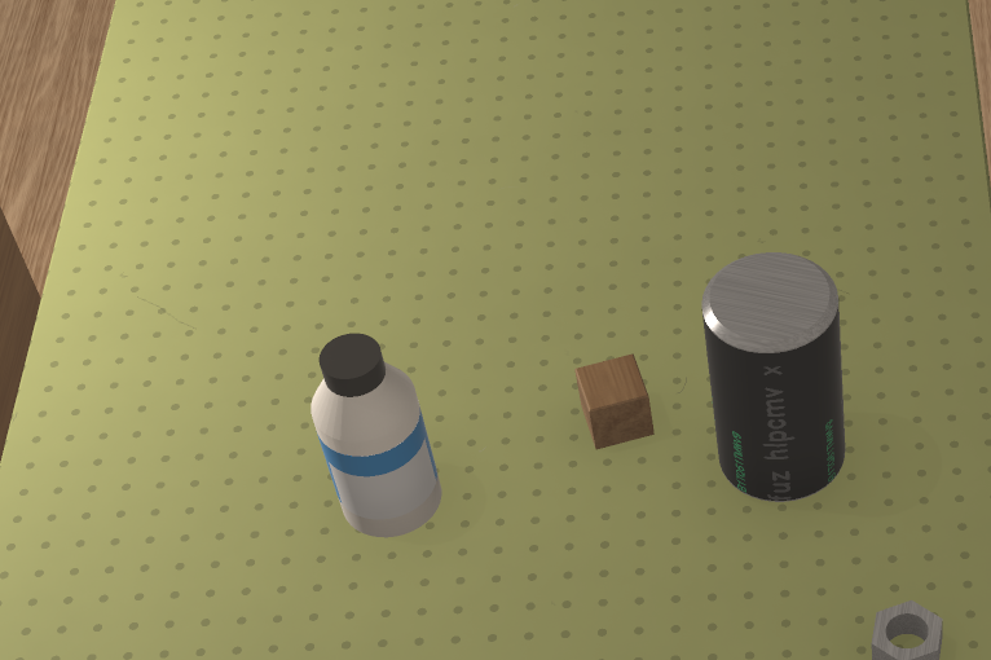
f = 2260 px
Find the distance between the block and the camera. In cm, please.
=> It's about 116.9 centimeters away.
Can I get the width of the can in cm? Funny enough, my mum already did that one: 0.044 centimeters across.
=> Roughly 6.5 centimeters. The 0.044 centimeters figure must have the wrong number or unit.
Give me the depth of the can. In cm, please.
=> Estimated at 108.2 centimeters.
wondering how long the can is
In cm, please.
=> That's around 13.1 centimeters.
